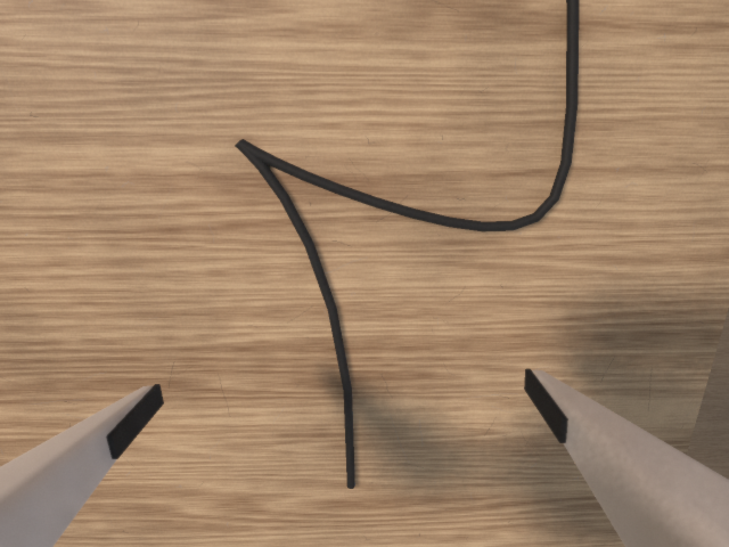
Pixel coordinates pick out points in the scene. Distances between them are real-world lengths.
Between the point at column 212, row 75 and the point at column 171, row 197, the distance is 0.044 m.
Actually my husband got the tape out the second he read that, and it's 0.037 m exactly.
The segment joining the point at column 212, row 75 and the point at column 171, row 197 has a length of 0.037 m.
